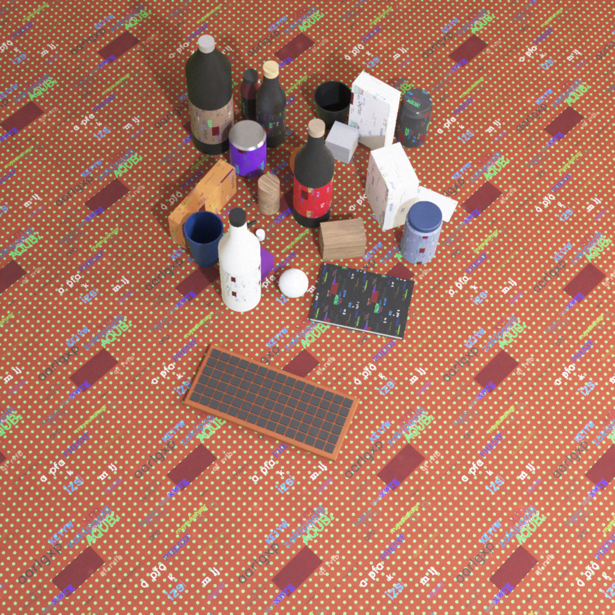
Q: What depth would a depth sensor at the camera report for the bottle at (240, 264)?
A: ~2.11m
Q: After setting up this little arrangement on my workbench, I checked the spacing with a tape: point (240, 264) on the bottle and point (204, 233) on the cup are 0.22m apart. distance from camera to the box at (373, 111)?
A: ~2.32m
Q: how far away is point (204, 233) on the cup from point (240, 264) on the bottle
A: 0.22m
